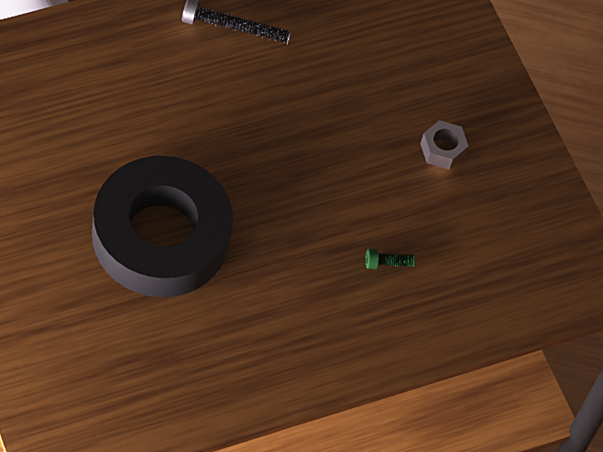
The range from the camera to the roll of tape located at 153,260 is 97.6 centimetres.
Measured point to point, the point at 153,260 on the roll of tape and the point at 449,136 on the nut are 16.5 centimetres apart.
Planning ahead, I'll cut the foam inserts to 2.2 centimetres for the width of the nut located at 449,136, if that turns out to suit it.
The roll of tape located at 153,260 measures 6.4 centimetres across.
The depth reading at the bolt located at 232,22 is 105.9 centimetres.
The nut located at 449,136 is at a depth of 103.7 centimetres.
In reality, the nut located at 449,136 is 2.1 centimetres wide.
